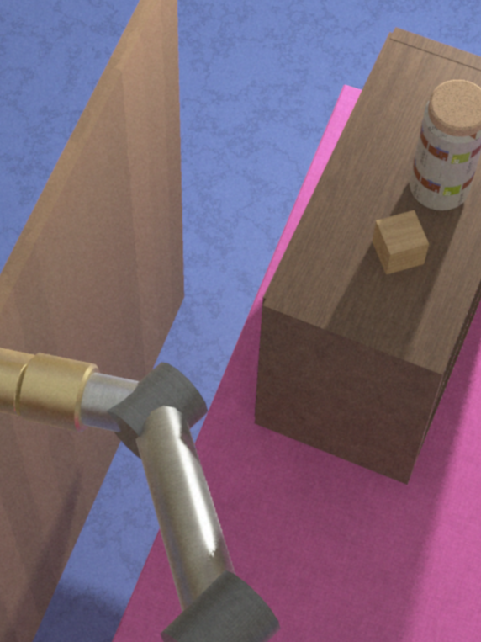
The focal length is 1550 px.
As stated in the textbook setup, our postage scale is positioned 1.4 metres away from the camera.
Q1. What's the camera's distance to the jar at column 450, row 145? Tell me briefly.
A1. I'd estimate 1.43 metres.

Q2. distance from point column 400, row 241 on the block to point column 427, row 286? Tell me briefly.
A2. Just about 0.06 metres.

